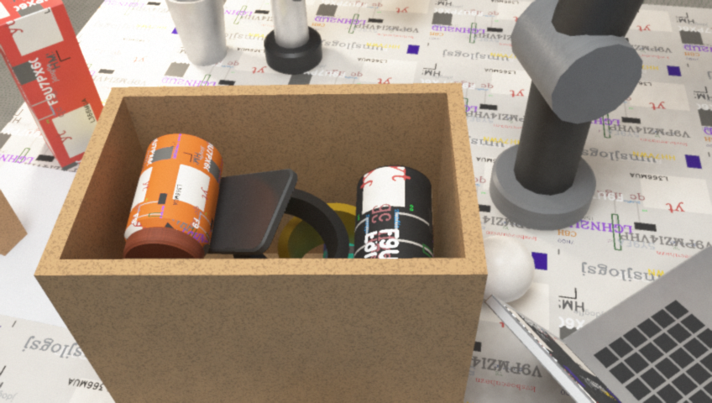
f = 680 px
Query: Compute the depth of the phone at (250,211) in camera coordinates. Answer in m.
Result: 0.528
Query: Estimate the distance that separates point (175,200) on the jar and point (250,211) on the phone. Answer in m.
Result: 0.057
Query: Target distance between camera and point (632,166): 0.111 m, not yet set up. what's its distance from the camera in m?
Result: 0.81
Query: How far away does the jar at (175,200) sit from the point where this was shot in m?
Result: 0.513
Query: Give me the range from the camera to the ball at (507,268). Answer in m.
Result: 0.64
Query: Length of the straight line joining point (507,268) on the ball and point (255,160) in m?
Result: 0.257
